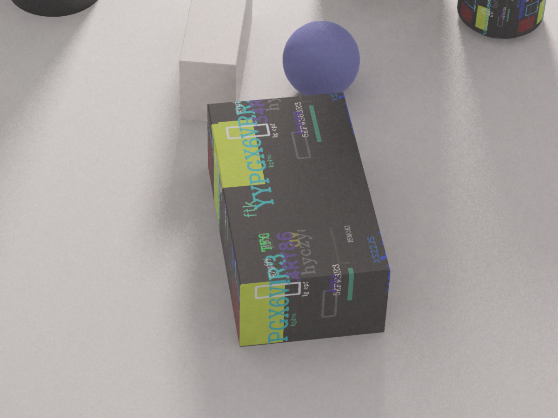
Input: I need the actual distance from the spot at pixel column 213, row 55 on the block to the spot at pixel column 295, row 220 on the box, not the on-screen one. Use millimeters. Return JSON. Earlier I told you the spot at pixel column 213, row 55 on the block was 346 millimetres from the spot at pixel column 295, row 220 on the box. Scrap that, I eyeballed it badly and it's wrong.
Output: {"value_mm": 173}
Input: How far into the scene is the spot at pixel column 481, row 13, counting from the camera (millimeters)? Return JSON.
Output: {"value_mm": 1301}
